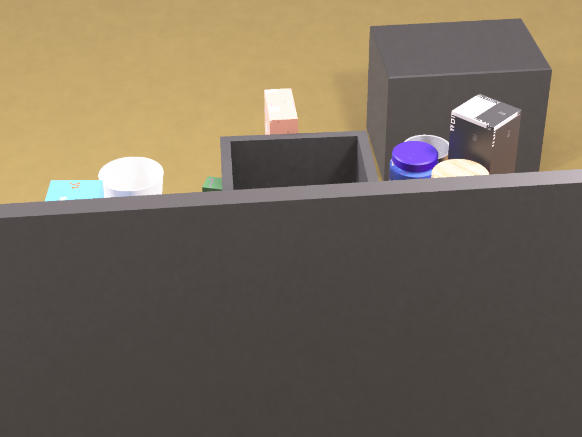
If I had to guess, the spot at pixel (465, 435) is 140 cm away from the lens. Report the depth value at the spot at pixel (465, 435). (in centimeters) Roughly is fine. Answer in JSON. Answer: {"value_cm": 114}
